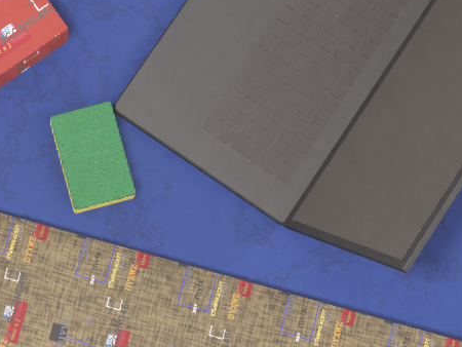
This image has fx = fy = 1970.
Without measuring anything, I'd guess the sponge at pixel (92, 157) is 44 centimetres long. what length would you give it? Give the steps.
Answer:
Depth ≈ 216.3 cm
Edge pixels: (80, 109), (105, 204)
Size in pixels = √((105 - 80)² + (204 - 109)²) = 98 px
Real size = depth × size in pixels / focal length = 216.3 × 98 / 1970 = 10.8 cm
